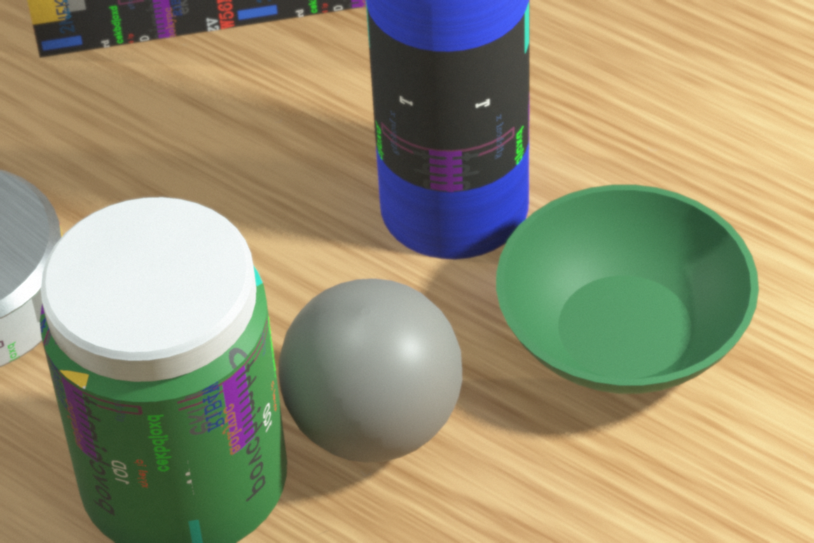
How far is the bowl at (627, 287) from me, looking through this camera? ~36.9 inches
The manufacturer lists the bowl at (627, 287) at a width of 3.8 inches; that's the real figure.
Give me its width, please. 3.8 inches
